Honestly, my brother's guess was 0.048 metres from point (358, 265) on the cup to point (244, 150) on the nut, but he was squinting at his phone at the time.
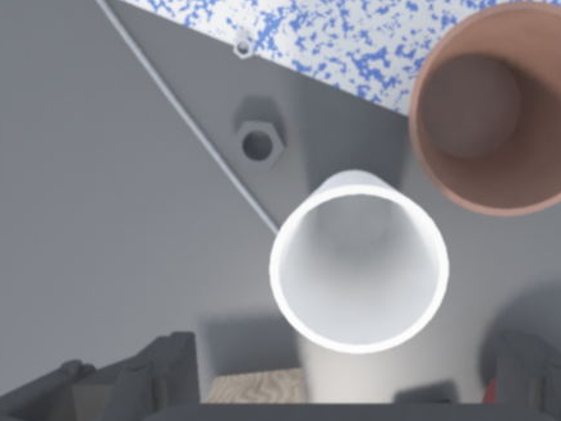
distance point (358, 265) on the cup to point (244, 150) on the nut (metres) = 0.09
